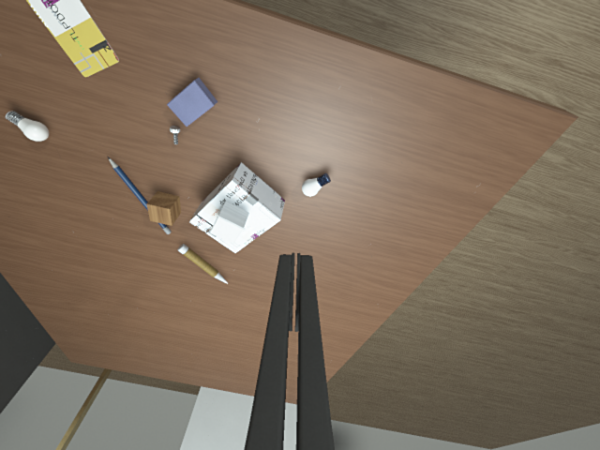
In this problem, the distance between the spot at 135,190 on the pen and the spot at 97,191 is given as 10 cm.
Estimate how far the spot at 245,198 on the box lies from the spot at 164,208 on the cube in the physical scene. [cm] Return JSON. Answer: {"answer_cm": 18.6}
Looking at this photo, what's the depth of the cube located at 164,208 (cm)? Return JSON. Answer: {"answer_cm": 54.2}
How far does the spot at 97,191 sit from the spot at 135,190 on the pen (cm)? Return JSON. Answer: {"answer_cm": 10}
